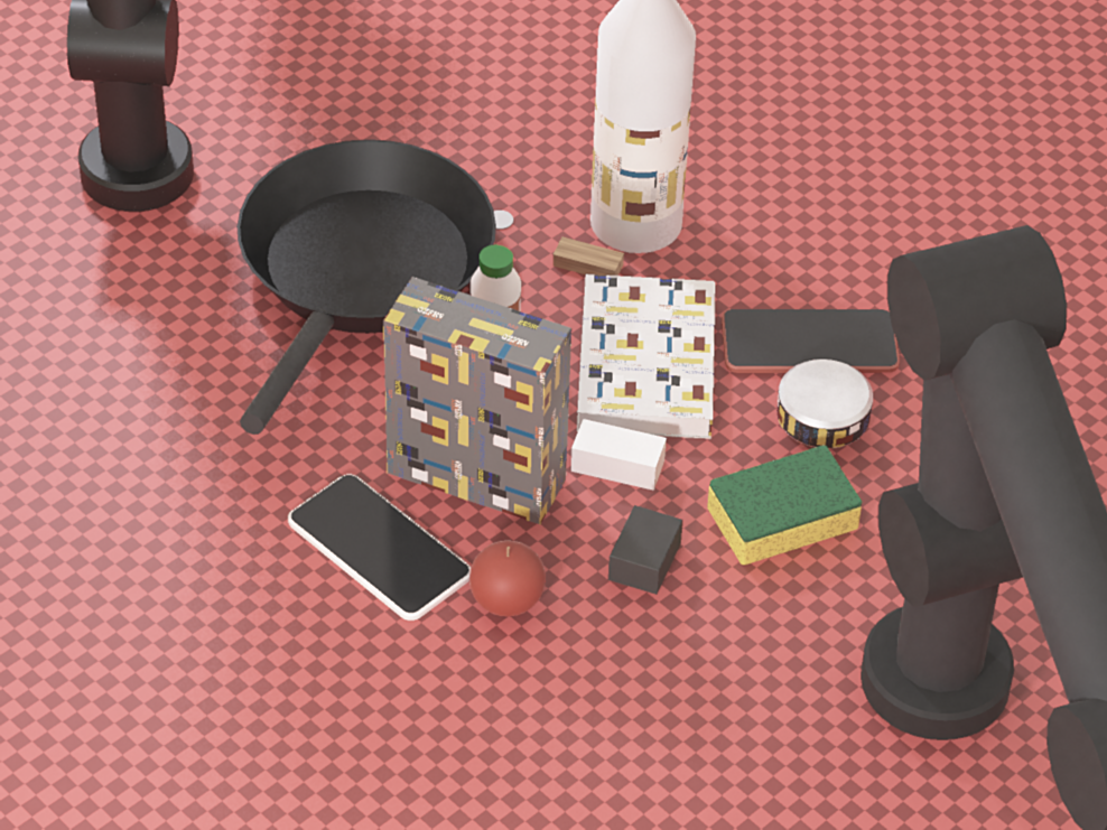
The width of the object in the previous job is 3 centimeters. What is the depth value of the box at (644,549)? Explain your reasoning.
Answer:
Physical size ≈ 5.1 cm
Edges: (618, 537), (672, 561)
Size in pixels = √((672 − 618)² + (561 − 537)²) = 59 px
Focal length ≈ 3090 px
Depth = focal length × physical size / size in pixels = 3090 × 5.1 / 59 = 267.1 cm
